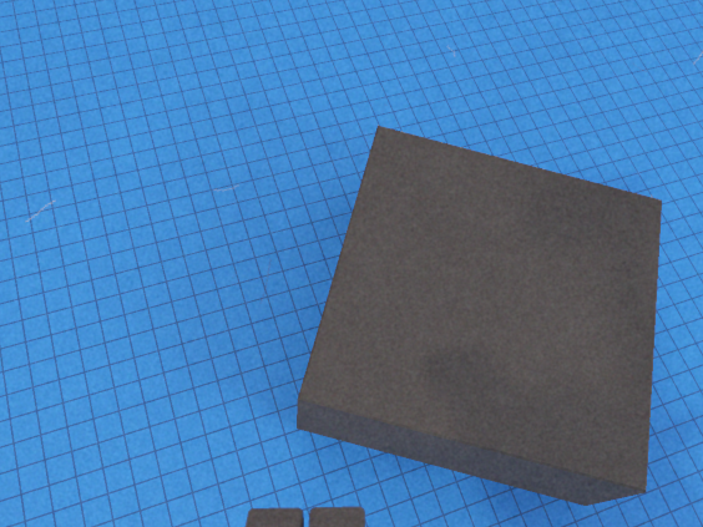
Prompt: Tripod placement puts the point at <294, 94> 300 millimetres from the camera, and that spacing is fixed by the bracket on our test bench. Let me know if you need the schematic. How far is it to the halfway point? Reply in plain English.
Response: It works out to 150 millimetres.

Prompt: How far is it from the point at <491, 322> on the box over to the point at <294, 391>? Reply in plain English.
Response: The segment joining the point at <491, 322> on the box and the point at <294, 391> has a length of 78 millimetres.

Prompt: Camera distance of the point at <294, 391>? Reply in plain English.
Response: The point at <294, 391> sits 243 millimetres from the camera.

